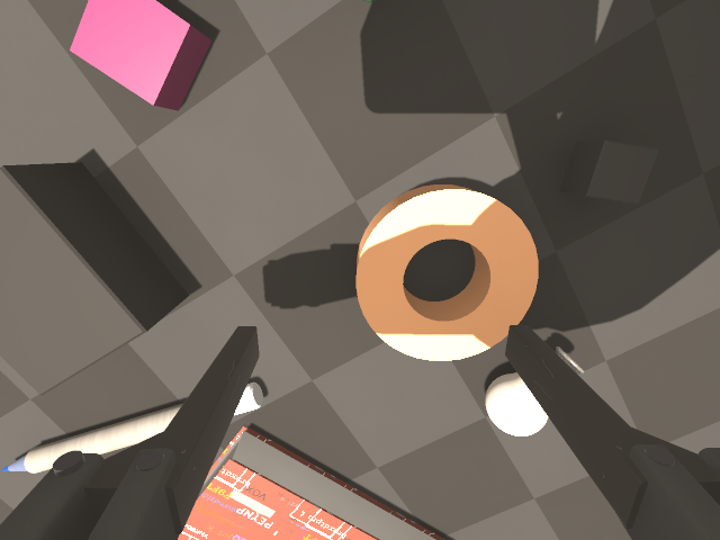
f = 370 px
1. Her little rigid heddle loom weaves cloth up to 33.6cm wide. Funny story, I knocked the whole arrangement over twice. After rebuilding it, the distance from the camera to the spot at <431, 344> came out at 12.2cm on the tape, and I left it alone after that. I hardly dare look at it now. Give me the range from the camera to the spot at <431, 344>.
12.2cm
